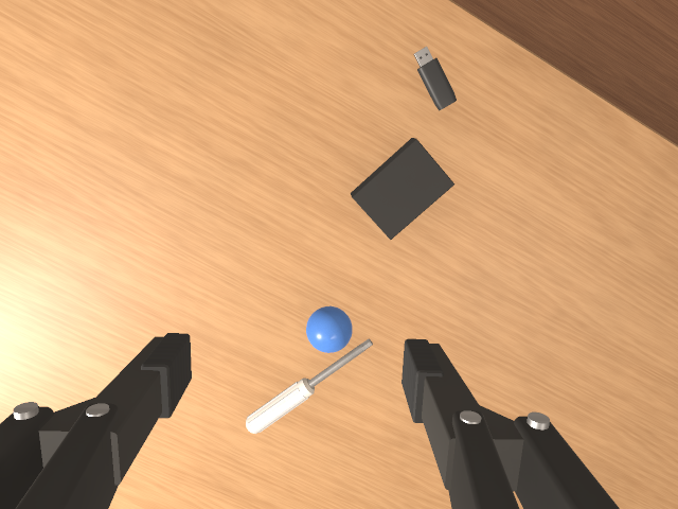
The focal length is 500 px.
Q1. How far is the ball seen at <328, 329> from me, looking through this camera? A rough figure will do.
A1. Somewhere near 44 cm.

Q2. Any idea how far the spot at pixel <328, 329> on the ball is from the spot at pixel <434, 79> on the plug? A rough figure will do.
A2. Approximately 23 cm.

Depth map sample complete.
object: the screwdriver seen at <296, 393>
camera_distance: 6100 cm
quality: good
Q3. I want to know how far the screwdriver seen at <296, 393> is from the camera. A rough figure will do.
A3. About 48 cm, going by the photo. Is 6100 cm a typo?

